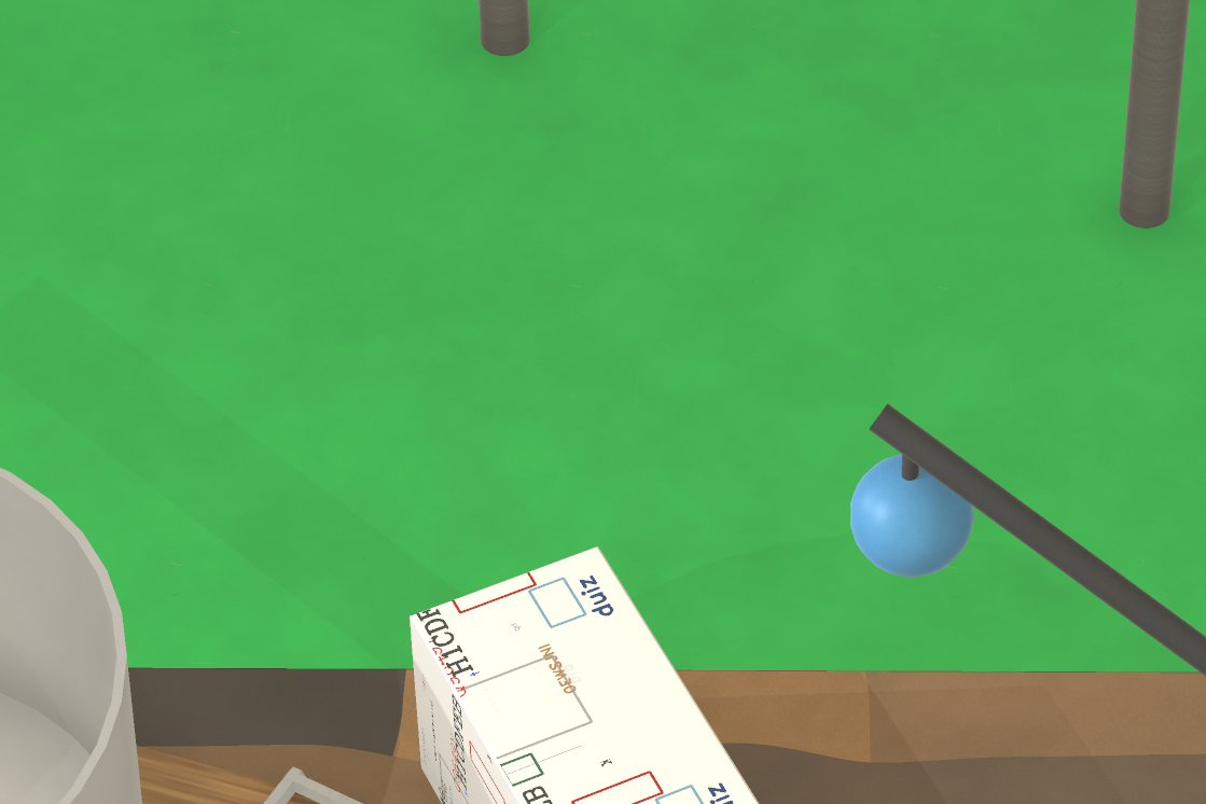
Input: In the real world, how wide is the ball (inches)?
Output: 1
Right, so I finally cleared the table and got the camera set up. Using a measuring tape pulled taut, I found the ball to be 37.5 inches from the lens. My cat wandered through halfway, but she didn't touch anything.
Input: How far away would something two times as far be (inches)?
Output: 75
